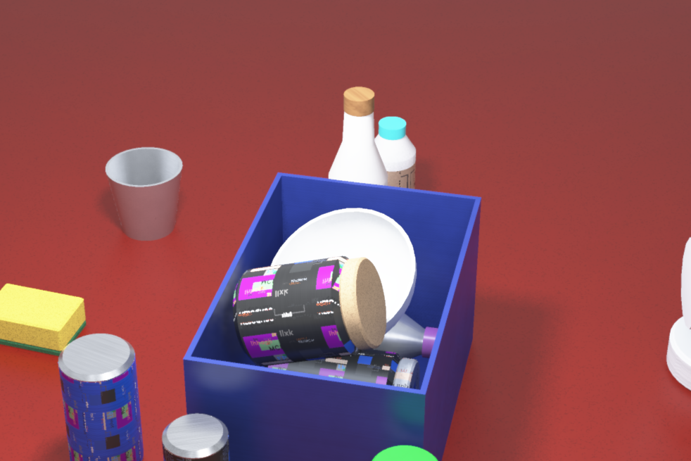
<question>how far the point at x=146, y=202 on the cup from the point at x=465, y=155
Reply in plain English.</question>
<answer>That's roughly 0.42 m.</answer>
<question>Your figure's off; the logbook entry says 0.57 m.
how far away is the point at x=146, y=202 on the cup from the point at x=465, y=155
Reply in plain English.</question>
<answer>0.57 m</answer>
